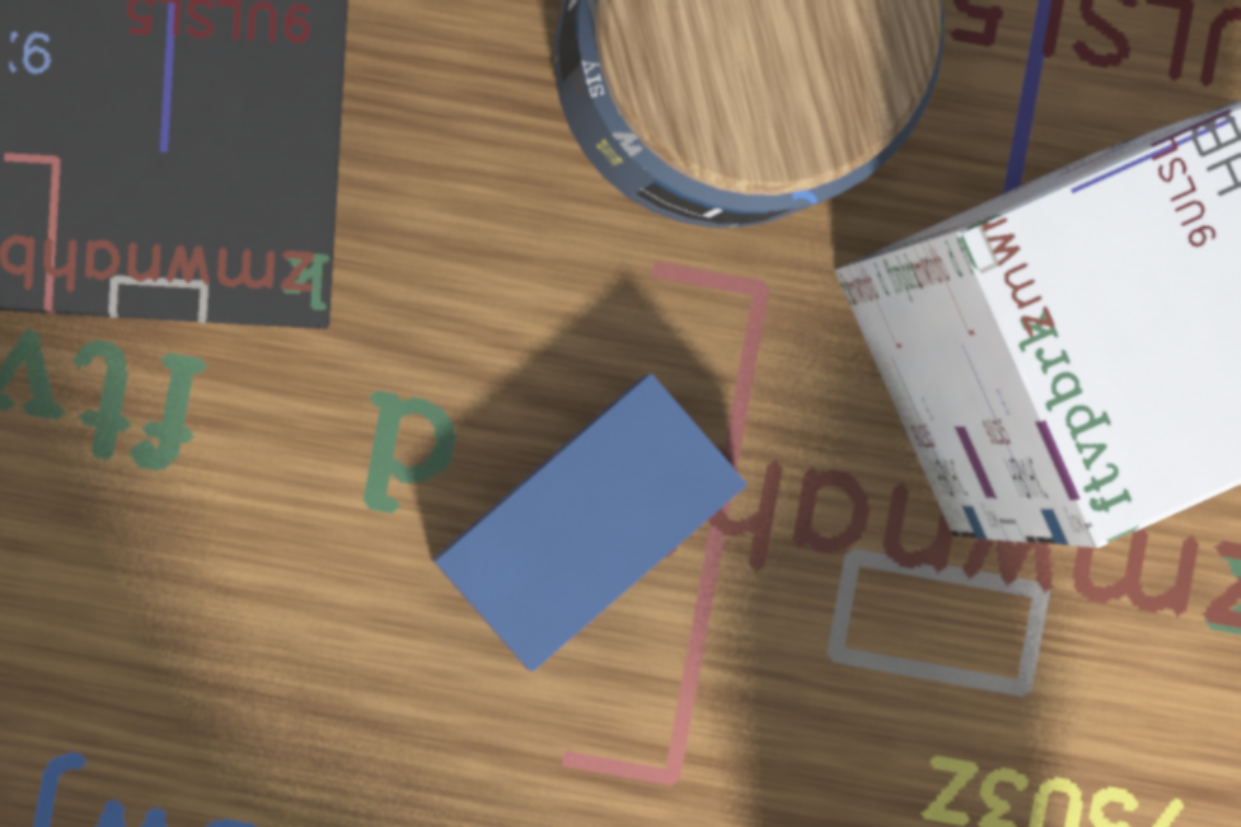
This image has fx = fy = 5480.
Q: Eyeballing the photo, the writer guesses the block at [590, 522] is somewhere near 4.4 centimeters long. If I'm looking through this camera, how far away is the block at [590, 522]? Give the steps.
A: Actual size ≈ 6.6 cm
Edge pixels: (480, 616), (697, 428)
Size in pixels = √((697 − 480)² + (616 − 428)²) = 287 px
Depth = focal length × actual size ÷ size in pixels = 5480 × 6.6 ÷ 287 = 126.0 cm
